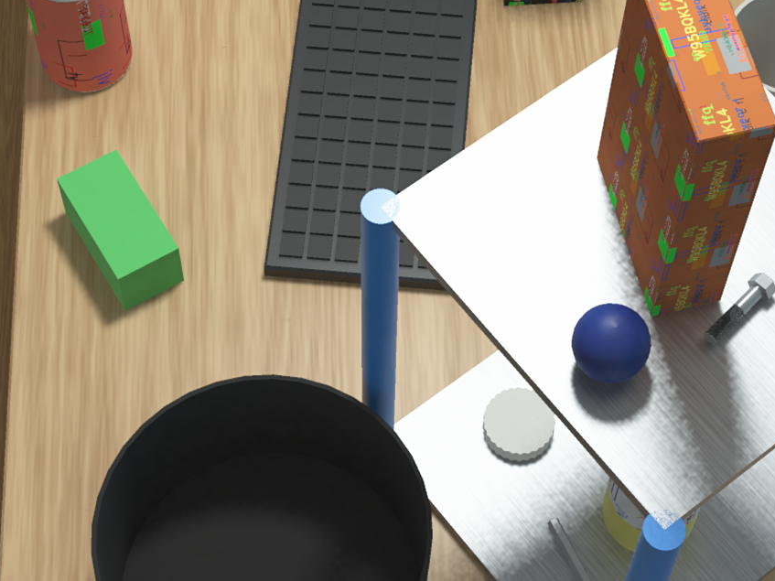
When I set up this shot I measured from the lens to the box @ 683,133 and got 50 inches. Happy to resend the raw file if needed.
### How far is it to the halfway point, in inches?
25 inches.

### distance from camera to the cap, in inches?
About 72.9 inches.

